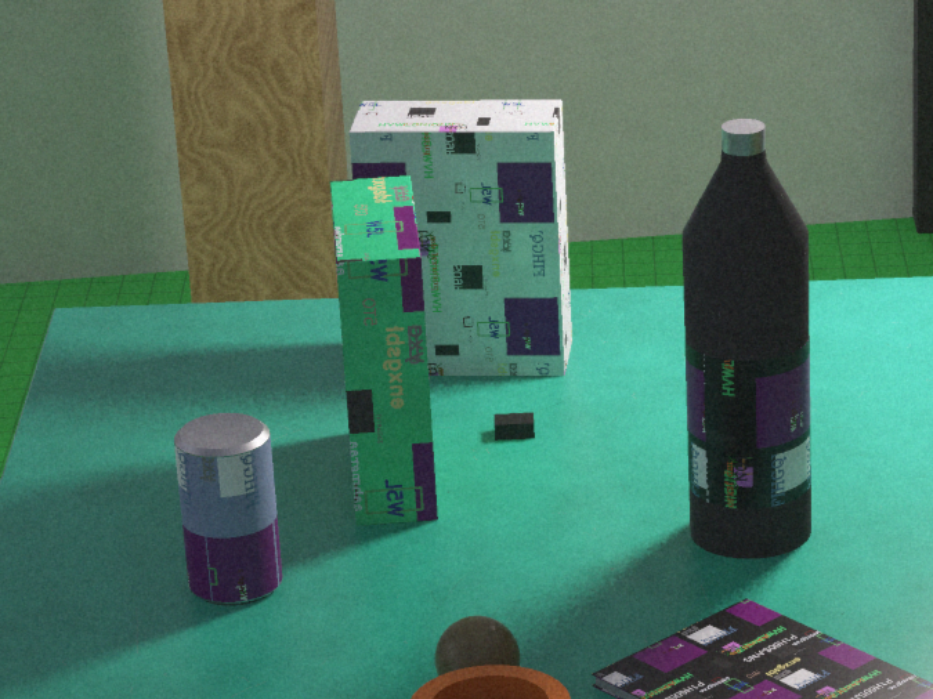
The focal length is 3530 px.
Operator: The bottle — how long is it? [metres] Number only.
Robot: 0.32
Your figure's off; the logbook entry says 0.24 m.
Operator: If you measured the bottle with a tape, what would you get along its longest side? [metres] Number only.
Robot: 0.24
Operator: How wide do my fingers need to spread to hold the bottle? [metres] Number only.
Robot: 0.07
